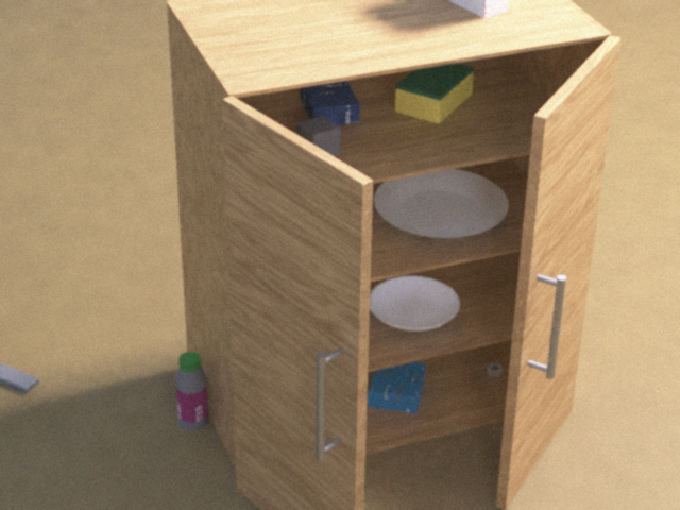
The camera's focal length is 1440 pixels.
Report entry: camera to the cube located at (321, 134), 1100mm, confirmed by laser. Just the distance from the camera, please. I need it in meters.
1.1 metres
